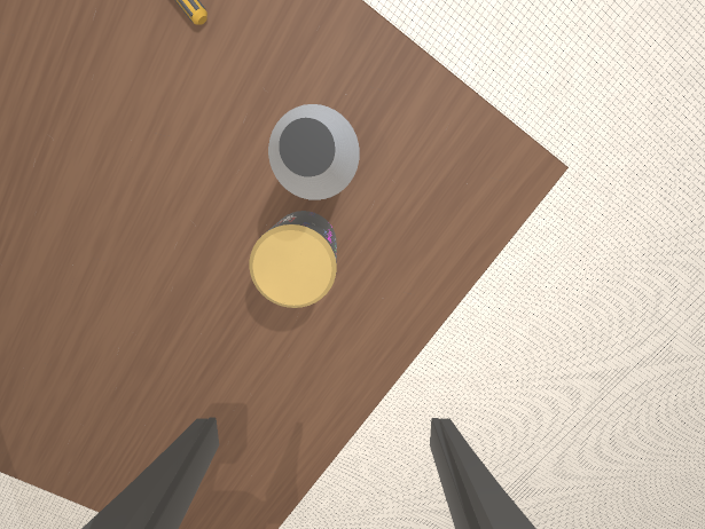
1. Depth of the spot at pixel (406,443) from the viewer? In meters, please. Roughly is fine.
About 1.58m.
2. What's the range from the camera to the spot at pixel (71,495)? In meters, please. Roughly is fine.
About 0.47m.
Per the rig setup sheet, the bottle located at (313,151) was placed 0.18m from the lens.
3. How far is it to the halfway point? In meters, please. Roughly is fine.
0.09m.
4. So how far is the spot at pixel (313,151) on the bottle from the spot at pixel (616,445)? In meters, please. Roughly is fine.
About 2.22m.
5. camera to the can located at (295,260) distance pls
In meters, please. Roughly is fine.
About 0.28m.
